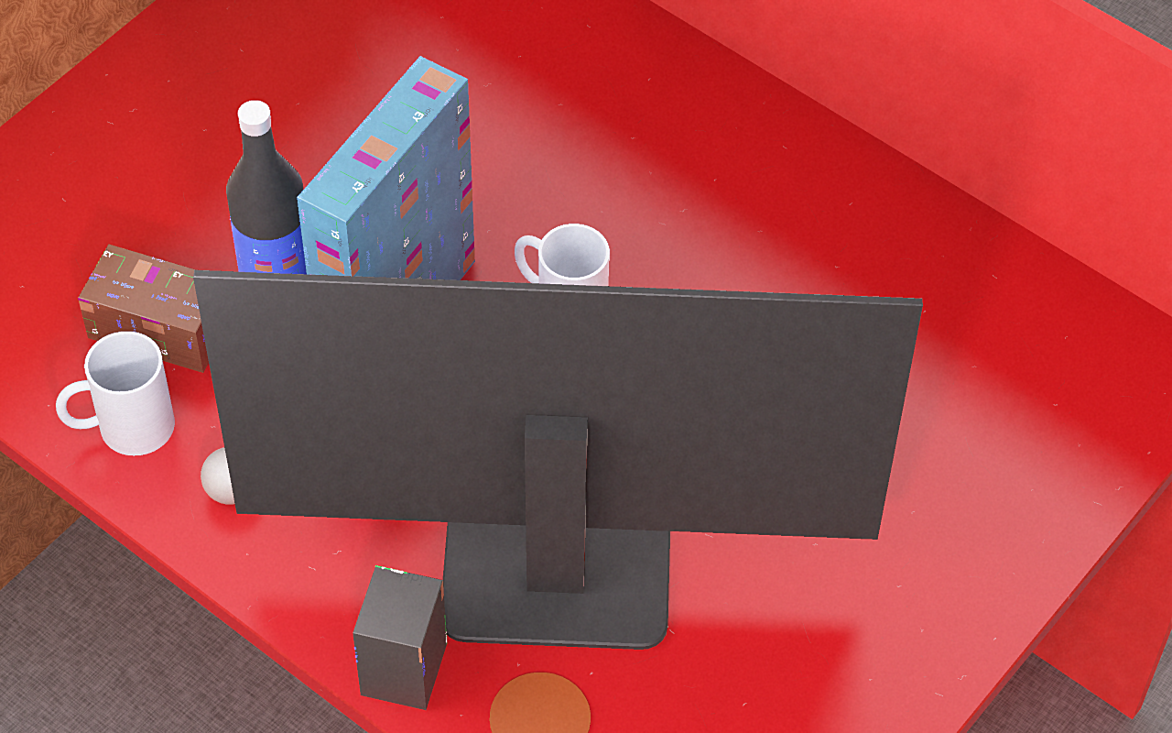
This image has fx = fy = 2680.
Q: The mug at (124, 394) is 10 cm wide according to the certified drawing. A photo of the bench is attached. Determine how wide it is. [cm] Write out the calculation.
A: True size = 10.0 cm (as stated)
There's nothing to calculate: the width is 10.0 cm.
